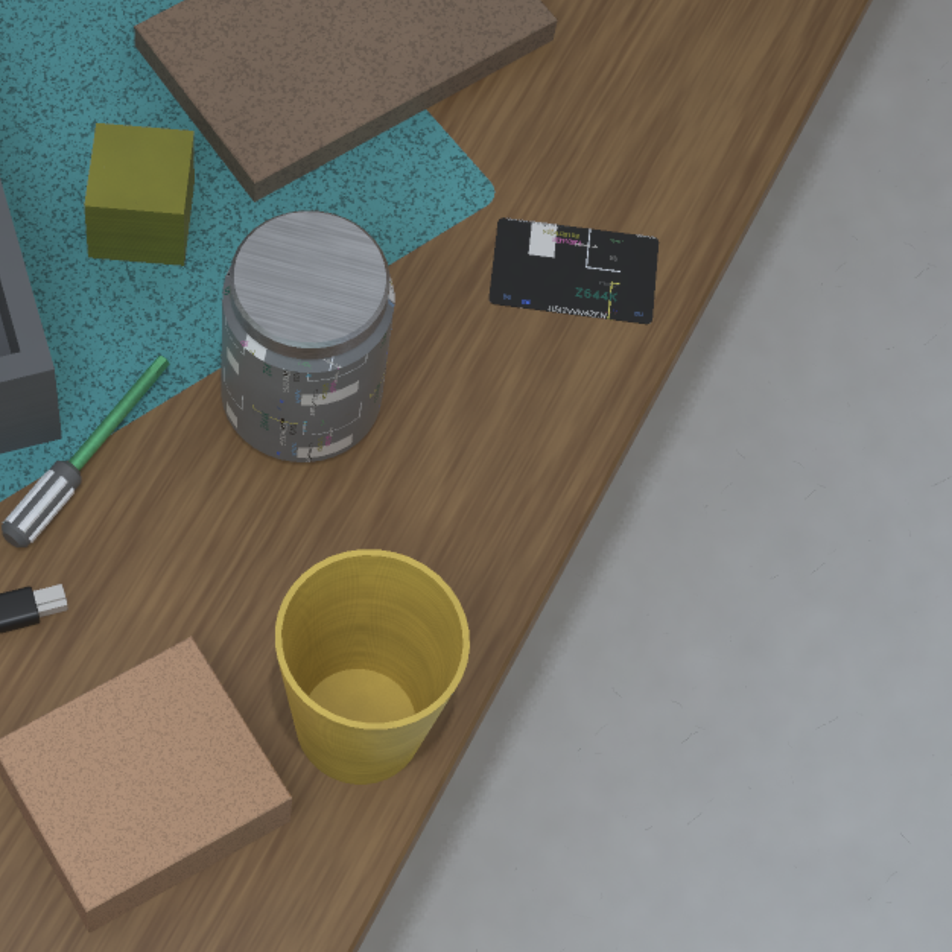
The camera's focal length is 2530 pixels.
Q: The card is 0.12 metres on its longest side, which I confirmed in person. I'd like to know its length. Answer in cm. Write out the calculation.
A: True size: about 12.0 cm, as given
No estimate is needed, so the answer is 12.0 cm.
